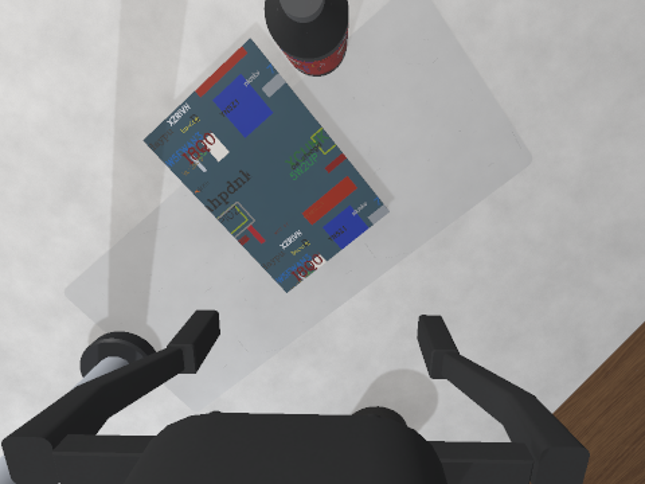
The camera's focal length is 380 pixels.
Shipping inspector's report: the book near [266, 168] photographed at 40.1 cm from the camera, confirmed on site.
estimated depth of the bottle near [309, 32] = 26.4 cm.
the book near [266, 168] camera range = 40.1 cm.
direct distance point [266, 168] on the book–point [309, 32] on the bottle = 16 cm.
